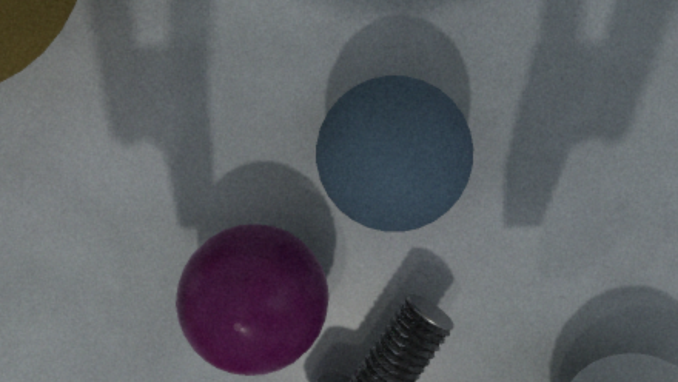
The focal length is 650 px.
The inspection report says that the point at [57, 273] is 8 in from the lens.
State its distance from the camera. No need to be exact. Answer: 8 in.
